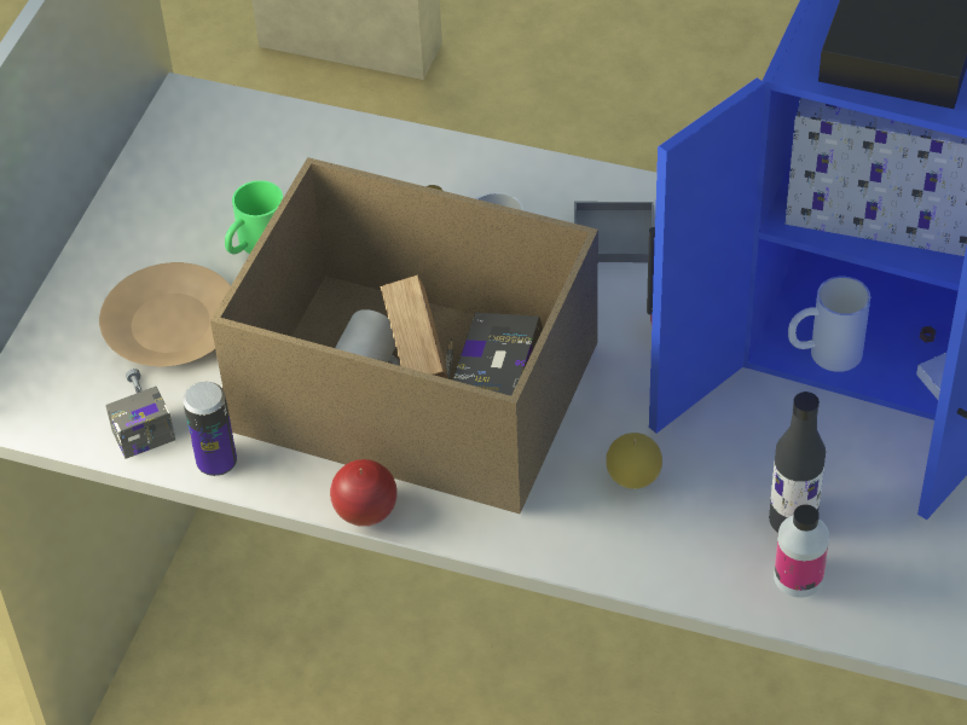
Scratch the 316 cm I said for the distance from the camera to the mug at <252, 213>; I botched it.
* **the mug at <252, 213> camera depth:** 324 cm
